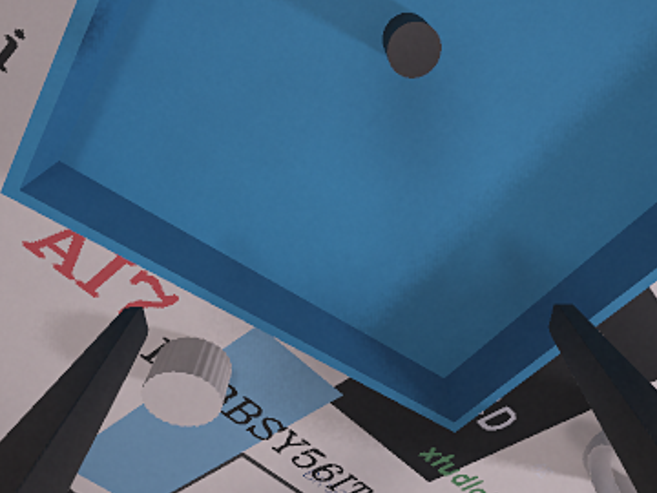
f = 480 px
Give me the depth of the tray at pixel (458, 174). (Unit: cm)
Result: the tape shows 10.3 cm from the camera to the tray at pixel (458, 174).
10.3 cm, as you mentioned.

